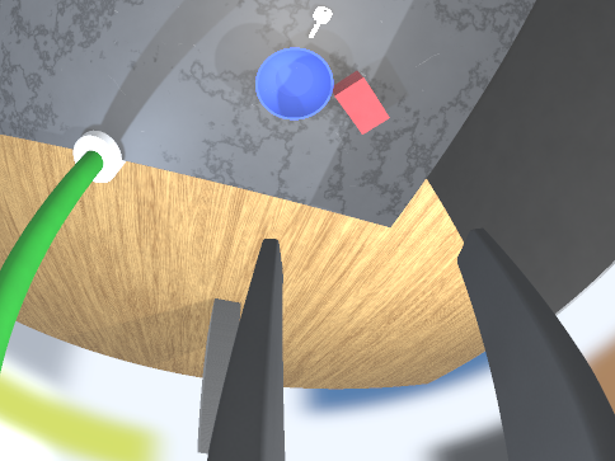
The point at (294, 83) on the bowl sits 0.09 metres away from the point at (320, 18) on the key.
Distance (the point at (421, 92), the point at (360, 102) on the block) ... 0.1 metres
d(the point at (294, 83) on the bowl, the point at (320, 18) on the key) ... 0.09 metres
